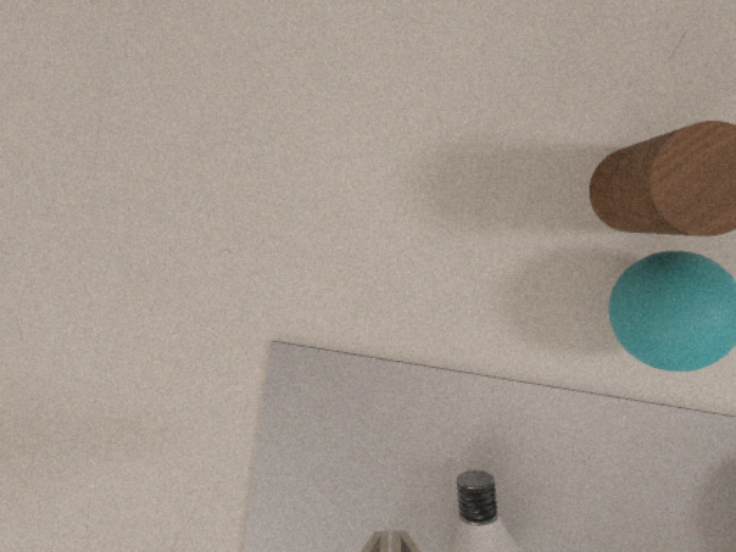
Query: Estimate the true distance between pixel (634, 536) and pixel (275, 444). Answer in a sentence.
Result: Pixel (634, 536) and pixel (275, 444) are 0.141 metres apart.
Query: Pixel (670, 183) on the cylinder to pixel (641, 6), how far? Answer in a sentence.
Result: The vector from pixel (670, 183) on the cylinder to pixel (641, 6) has a length of 0.084 metres.
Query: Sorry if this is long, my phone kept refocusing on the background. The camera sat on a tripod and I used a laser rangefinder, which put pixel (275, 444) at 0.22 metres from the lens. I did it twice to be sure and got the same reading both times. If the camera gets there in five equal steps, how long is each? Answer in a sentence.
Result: Going by the figure you gave, it's 0.044 metres.
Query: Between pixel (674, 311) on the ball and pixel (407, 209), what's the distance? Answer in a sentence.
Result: Taking depth into account, pixel (674, 311) on the ball and pixel (407, 209) are 0.093 metres apart.
